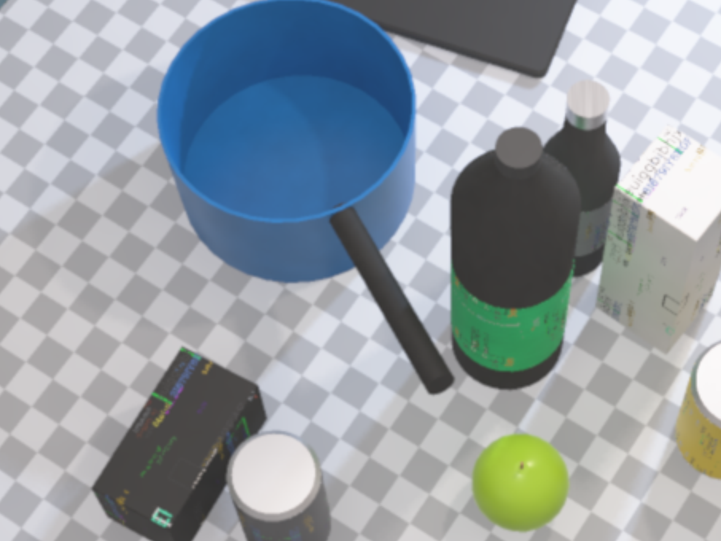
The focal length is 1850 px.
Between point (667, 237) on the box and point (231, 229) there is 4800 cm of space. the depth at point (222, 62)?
I'd estimate 150 cm.
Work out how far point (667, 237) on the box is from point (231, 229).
I think there's been a mix-up: it looks like 34 cm, not 4800 cm.
